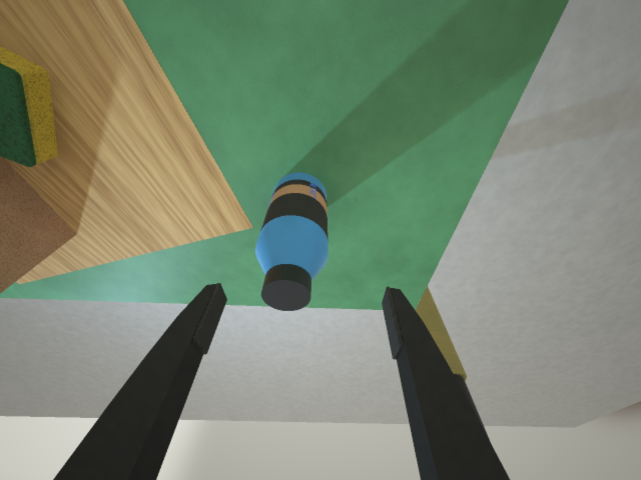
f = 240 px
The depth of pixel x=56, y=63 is 17.3 cm.
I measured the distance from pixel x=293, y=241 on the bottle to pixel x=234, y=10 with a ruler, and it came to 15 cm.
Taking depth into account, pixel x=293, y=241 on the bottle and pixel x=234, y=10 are 15 cm apart.
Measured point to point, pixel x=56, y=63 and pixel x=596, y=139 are 165.9 cm apart.
